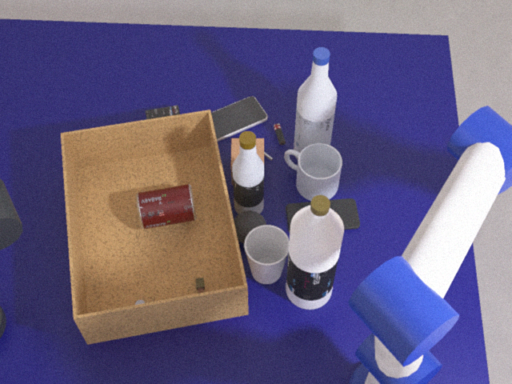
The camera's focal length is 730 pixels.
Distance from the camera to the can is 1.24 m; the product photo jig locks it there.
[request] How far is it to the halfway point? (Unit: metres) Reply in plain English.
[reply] It works out to 0.62 m.
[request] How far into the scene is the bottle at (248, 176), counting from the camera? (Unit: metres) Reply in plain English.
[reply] The camera is 1.19 m from the bottle at (248, 176).
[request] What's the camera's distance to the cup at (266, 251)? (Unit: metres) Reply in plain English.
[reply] 1.24 m.
